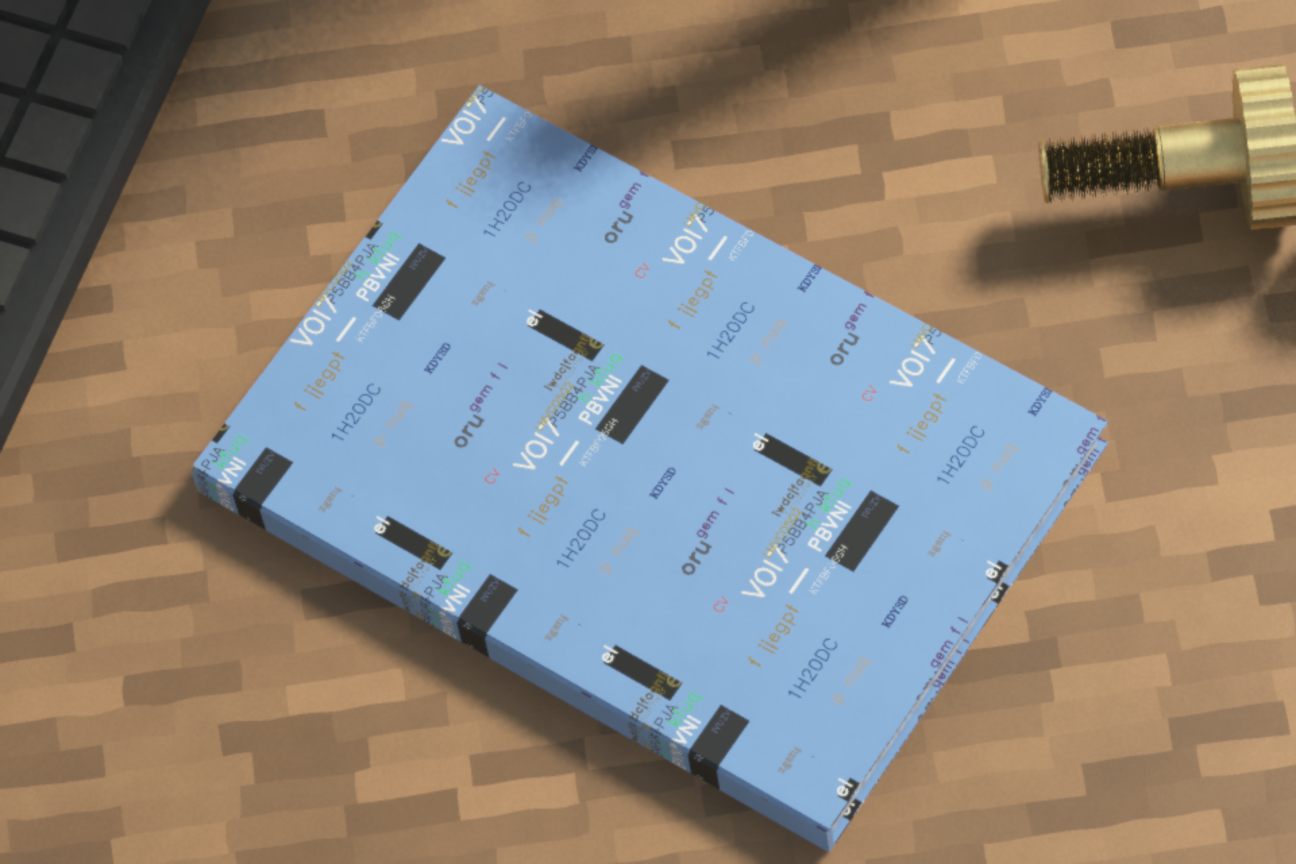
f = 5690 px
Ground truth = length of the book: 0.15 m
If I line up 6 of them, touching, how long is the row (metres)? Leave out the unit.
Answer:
0.9
